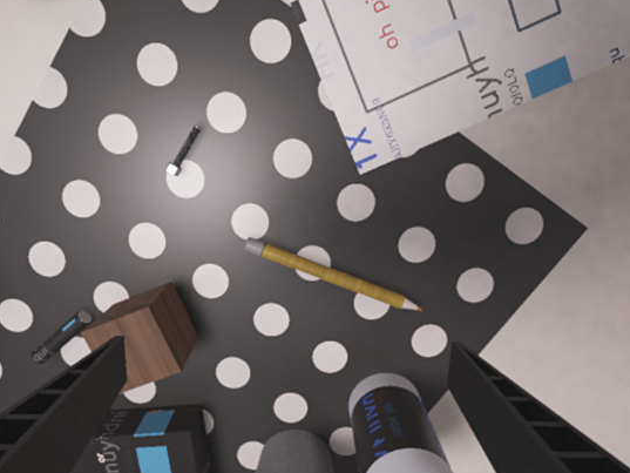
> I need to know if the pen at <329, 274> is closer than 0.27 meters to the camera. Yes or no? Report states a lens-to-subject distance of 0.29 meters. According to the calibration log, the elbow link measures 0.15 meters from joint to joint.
no
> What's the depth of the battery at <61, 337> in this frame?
That's 0.29 meters.
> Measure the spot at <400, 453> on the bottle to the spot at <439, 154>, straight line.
I get 0.18 meters.
